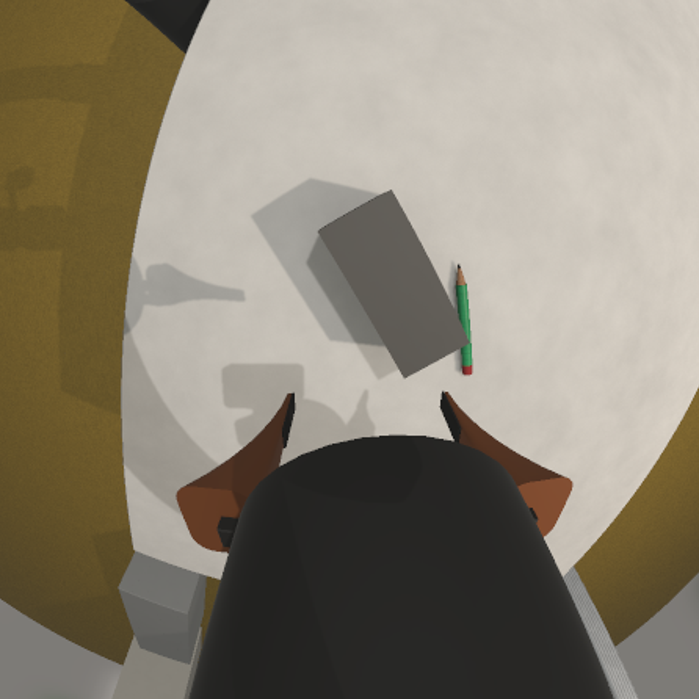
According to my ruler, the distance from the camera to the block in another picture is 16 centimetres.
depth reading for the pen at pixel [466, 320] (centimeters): 29
